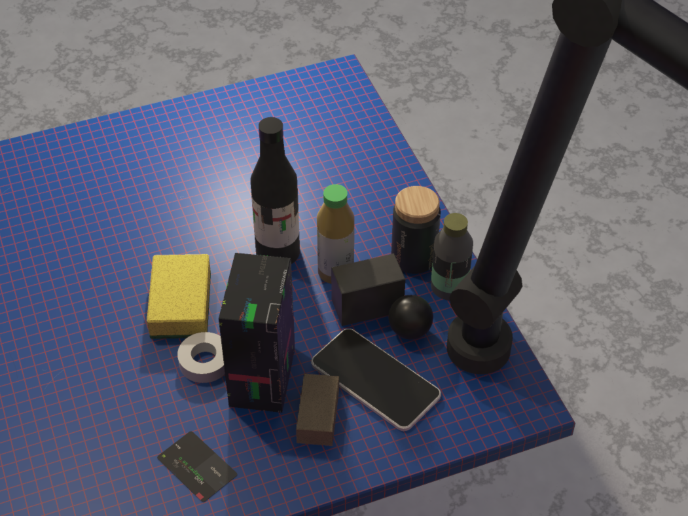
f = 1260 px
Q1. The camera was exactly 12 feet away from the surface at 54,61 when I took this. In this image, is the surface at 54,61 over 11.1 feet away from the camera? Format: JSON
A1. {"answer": true}

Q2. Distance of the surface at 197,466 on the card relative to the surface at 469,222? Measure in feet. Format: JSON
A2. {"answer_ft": 5.4}

